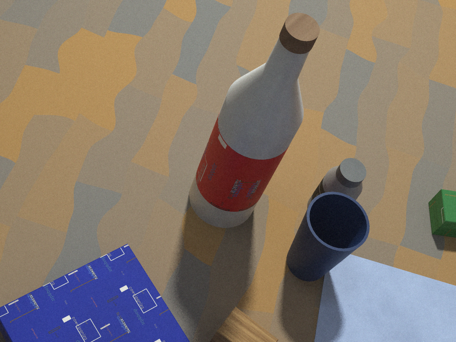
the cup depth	34in
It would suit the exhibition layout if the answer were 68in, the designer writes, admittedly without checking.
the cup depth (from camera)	34in
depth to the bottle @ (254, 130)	28.8in
